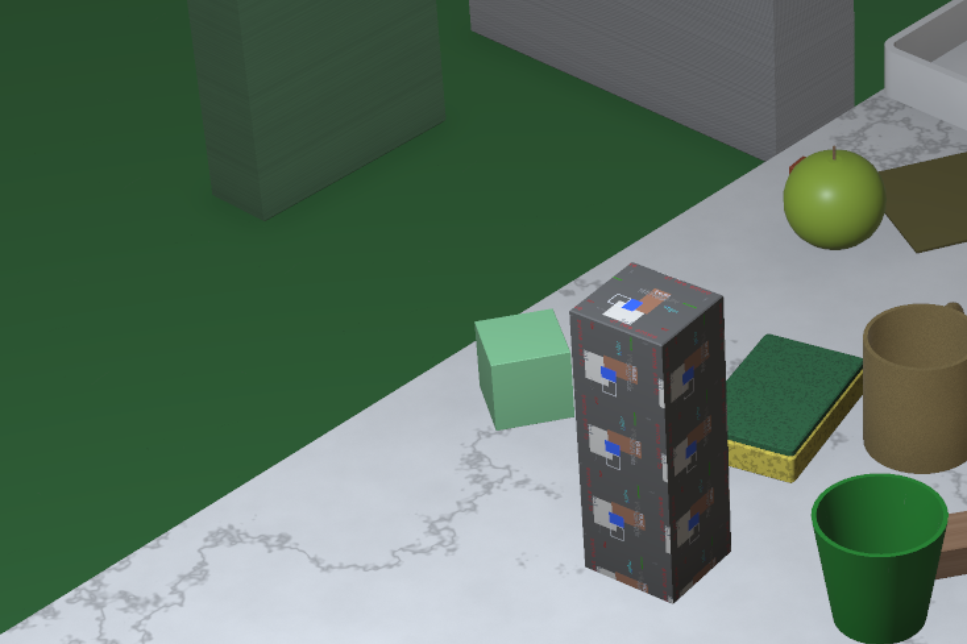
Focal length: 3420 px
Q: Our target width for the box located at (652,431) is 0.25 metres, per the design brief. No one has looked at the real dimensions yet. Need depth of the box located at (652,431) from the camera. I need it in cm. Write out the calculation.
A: Physical size ≈ 9.0 cm
Edges: (577, 435), (726, 430)
Size in the image = √((726 − 577)² + (435 − 430)²) = 149 px
Distance from the camera = focal length × physical size / size in the image = 3420 × 9.0 / 149 = 206.6 cm
